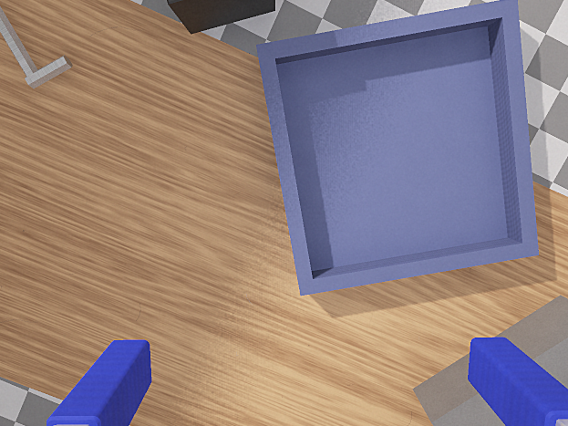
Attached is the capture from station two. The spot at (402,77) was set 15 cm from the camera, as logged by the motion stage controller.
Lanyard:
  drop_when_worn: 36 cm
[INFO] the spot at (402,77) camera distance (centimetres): 15
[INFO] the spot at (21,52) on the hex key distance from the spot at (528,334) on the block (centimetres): 21.5
